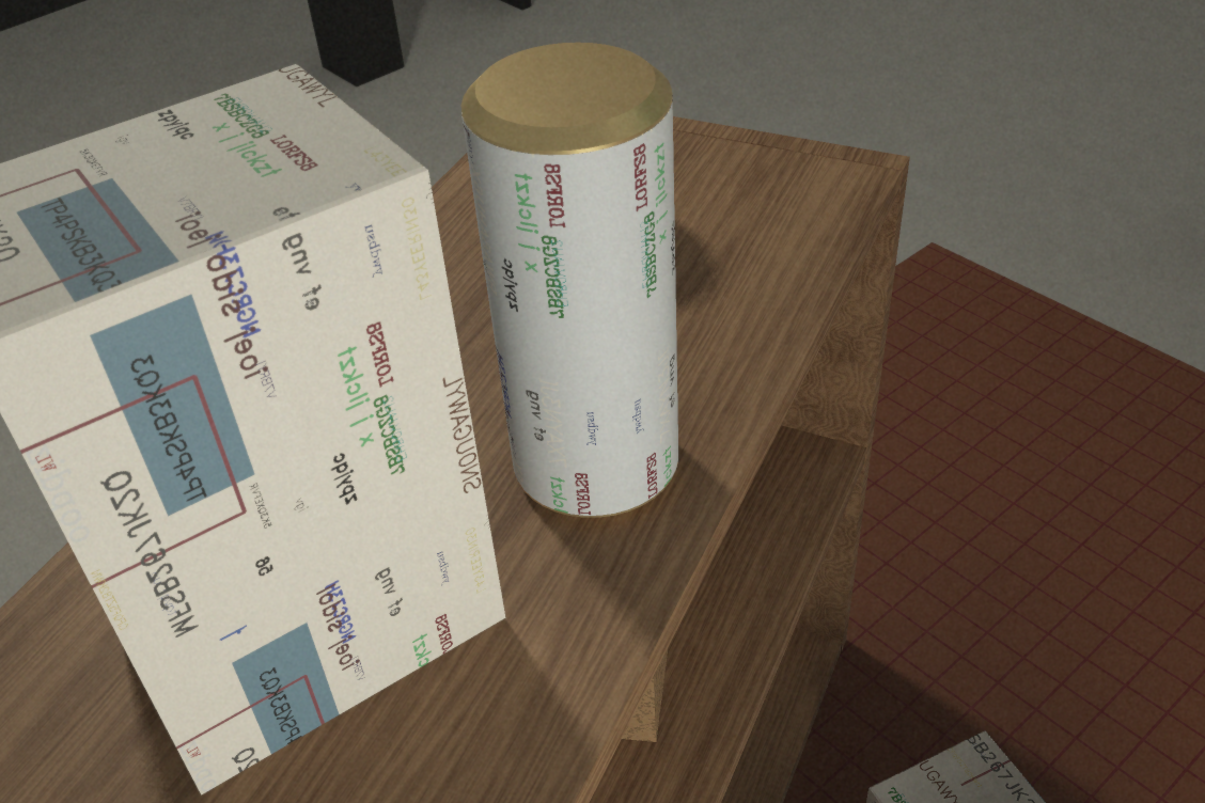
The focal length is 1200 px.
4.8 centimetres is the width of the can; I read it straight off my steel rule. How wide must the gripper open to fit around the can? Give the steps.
True size = 4.8 cm (your figure)
No estimate is needed, so the answer is 4.8 cm.
